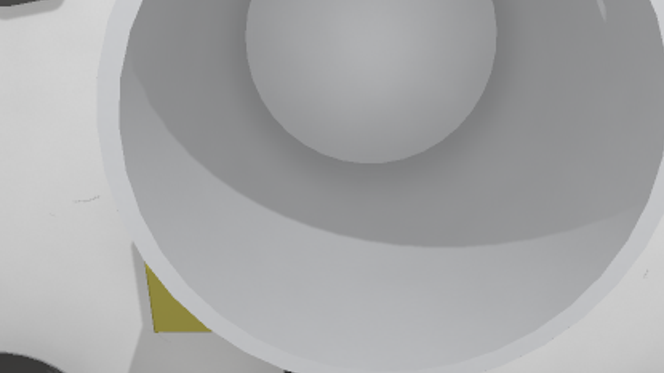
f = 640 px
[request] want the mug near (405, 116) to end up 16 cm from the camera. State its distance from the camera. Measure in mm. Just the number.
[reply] 195
